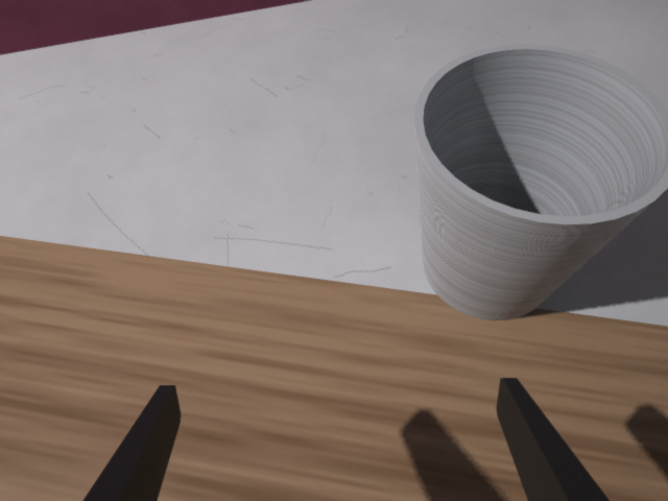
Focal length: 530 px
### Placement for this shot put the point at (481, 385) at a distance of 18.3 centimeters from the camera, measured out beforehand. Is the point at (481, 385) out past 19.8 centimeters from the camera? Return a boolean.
False

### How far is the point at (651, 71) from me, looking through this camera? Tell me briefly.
The point at (651, 71) is at a depth of 27.1 centimeters.

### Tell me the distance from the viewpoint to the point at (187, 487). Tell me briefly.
The camera is separated from the point at (187, 487) by 16.7 centimeters.

